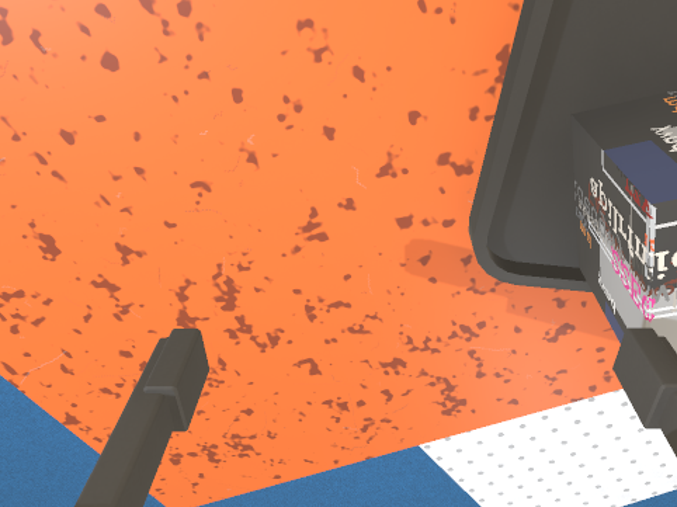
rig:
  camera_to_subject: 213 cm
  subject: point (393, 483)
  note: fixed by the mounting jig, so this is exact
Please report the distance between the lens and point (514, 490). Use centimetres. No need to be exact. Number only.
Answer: 30
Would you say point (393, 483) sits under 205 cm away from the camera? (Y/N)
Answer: N
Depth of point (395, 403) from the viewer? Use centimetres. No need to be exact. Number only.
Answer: 26
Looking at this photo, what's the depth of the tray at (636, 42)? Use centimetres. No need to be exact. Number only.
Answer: 15
